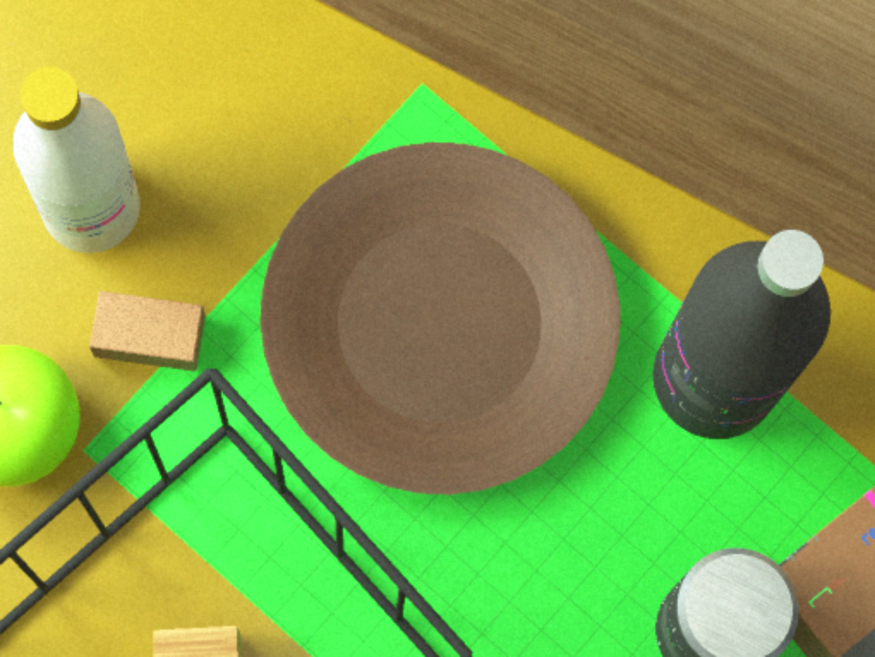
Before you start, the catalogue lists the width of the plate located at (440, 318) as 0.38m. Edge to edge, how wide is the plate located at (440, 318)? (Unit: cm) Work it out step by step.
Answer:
Physical span = 38.0 cm (given)
No estimate is needed, so the answer is 38.0 cm.
